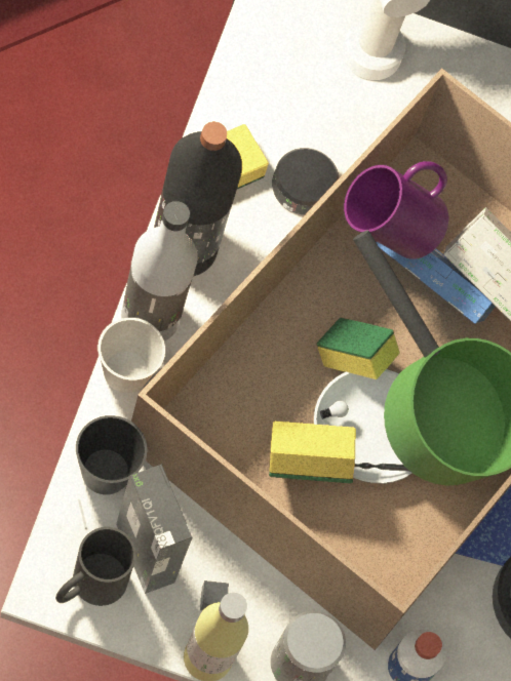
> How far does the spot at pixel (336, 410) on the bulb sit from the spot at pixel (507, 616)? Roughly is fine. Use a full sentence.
The vector from the spot at pixel (336, 410) on the bulb to the spot at pixel (507, 616) has a length of 0.3 metres.
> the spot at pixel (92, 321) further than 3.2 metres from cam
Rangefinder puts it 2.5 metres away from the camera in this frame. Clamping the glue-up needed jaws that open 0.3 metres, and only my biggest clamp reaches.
Nope.
